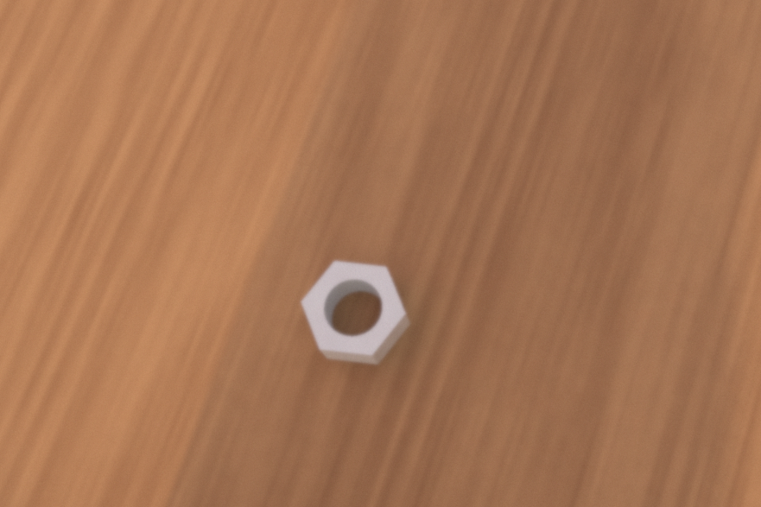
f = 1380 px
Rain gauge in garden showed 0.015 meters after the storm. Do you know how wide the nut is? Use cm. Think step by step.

Distance ≈ 19.3 cm
Opposite edges: (312, 330), (398, 295)
Span in pixels = sqrt((398 - 312)^2 + (330 - 295)^2) = 93 px
Actual span = distance * span in pixels / focal length = 19.3 * 93 / 1380 = 1.3 cm
